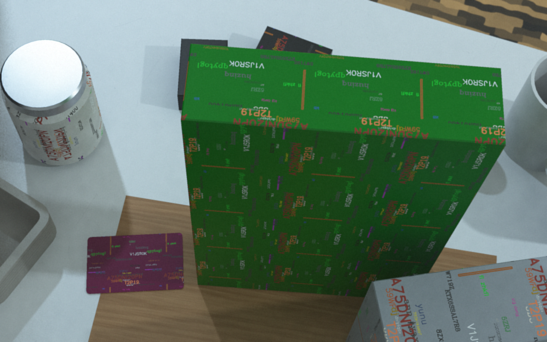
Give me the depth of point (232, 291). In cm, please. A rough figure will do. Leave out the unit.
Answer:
77
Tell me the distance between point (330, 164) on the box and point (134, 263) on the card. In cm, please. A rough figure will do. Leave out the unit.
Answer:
30
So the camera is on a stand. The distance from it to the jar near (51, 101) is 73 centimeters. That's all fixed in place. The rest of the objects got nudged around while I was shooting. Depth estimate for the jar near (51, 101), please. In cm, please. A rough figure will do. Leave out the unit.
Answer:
73
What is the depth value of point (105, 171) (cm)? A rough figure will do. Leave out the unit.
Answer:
82
